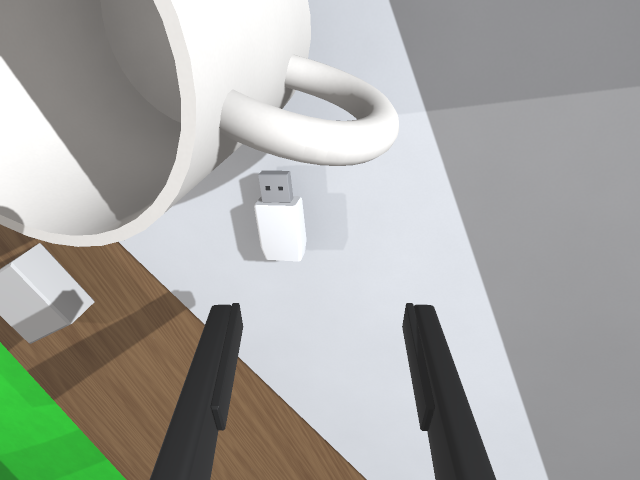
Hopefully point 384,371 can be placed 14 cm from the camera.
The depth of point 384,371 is 22.3 cm.
